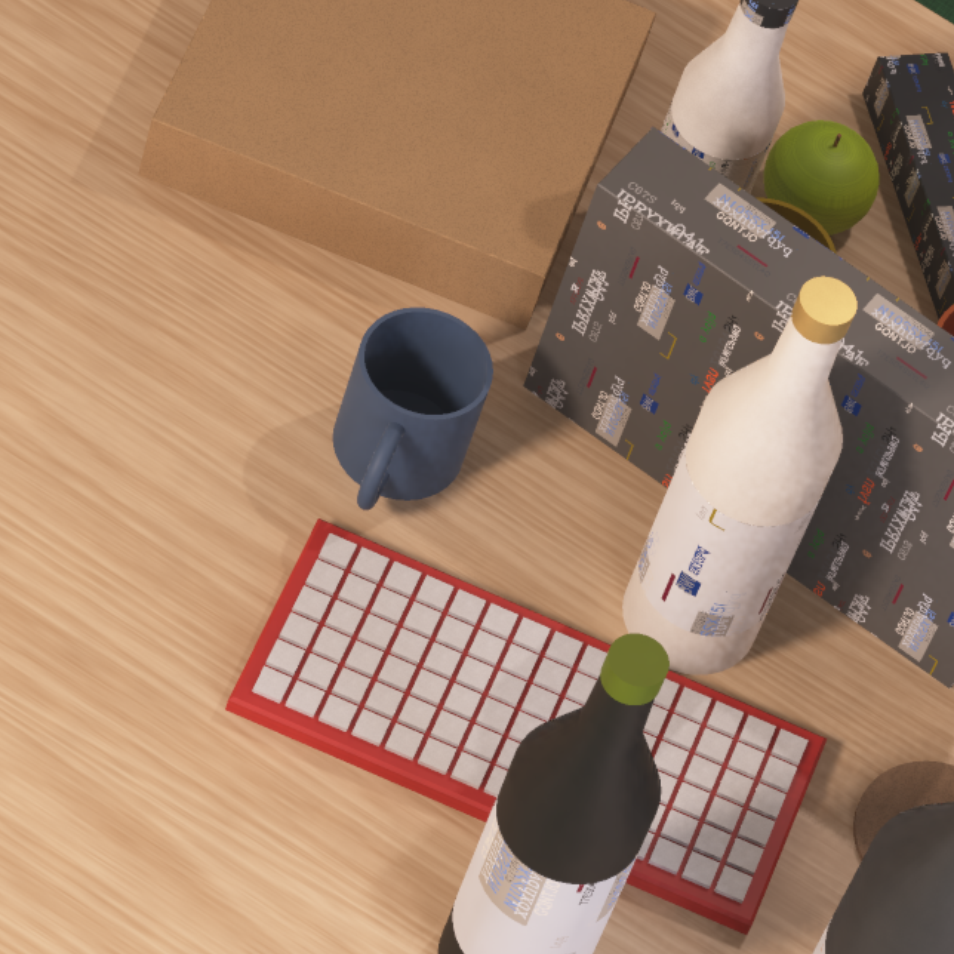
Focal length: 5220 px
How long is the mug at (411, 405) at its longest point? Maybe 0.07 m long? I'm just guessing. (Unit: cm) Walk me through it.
Distance ≈ 284.7 cm
Endpoints: (381, 495), (442, 312)
Apparent size = √((442 - 381)² + (495 - 312)²) = 193 px
True size = distance · apparent size / focal length = 284.7 · 193 / 5220 = 10.5 cm
